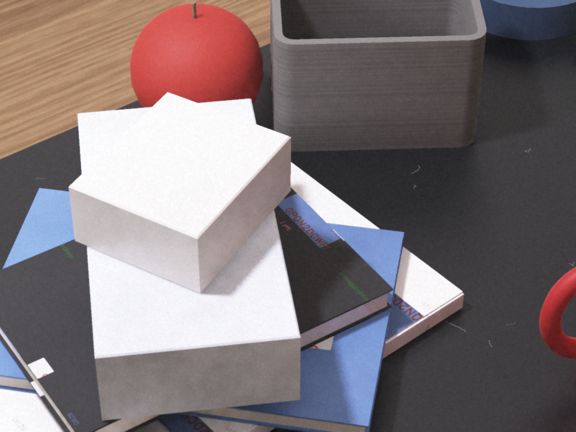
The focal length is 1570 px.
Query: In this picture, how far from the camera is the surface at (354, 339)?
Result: 0.75 meters.
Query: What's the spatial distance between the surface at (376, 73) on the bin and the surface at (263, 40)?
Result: 1.688 meters.
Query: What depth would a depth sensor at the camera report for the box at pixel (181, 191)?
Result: 0.694 meters.
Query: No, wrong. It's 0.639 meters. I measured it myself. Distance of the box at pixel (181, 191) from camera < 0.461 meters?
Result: No.
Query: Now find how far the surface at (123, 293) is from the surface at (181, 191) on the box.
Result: 0.048 meters.
